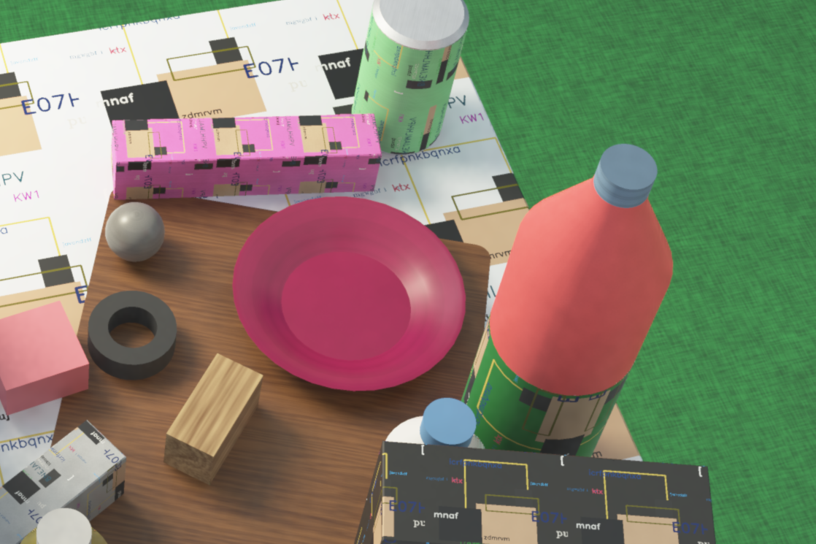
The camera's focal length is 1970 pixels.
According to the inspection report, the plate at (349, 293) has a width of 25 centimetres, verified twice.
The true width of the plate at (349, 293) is 25 centimetres.
